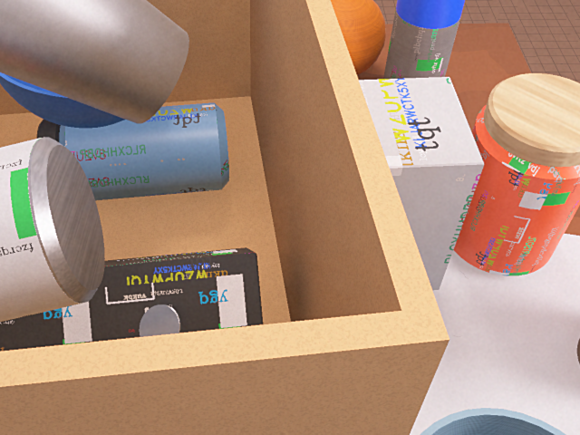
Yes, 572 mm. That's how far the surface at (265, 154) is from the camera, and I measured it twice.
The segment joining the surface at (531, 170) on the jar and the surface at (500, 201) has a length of 36 mm.
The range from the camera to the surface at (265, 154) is 572 mm.
